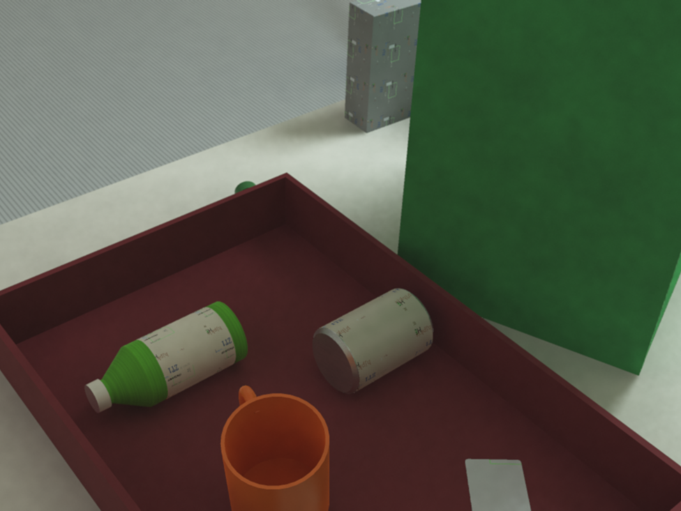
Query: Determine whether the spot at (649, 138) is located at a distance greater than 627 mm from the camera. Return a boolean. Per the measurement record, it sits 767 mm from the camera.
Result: true
